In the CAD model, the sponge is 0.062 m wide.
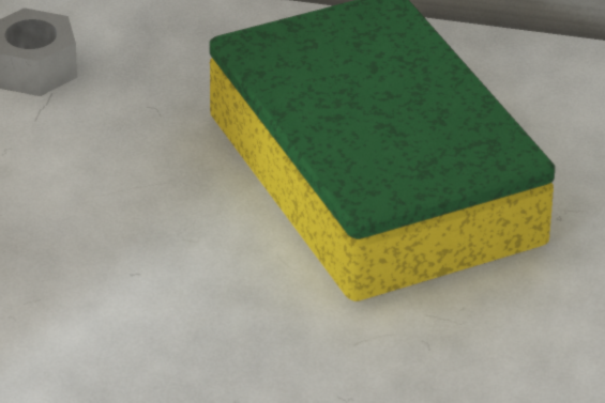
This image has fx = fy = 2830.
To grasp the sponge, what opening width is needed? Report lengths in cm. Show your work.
Actual size ≈ 6.2 cm (from the question)
There's nothing to calculate: the width is 6.2 cm.
